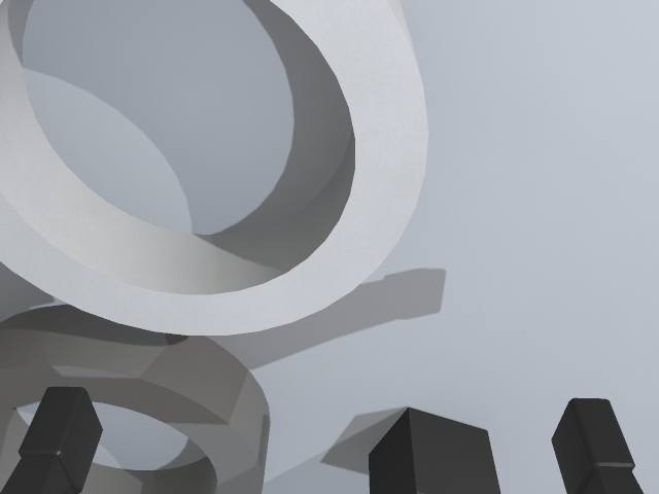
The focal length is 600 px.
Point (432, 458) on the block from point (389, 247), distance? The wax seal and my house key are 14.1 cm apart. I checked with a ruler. I'd say 9.4 cm.
